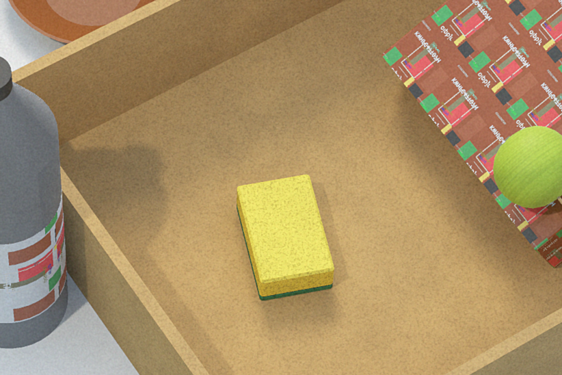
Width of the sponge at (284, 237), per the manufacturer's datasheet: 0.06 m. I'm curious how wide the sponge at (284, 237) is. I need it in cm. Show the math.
Actual size = 6.0 cm (from the question)
No estimate is needed, so the answer is 6.0 cm.
